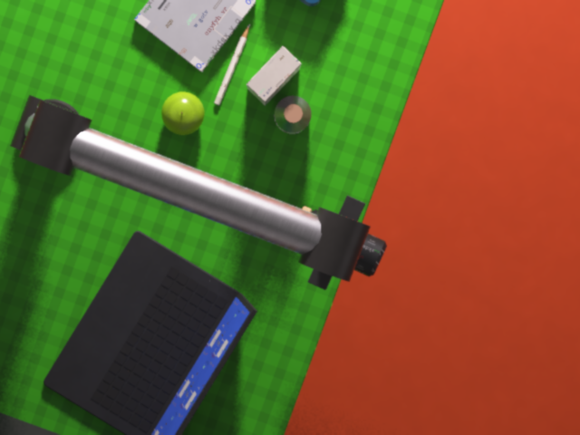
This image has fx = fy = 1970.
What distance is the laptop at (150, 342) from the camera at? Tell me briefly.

The depth is 3.35 metres.

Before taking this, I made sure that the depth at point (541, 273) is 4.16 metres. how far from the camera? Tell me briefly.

4.16 metres from the camera.

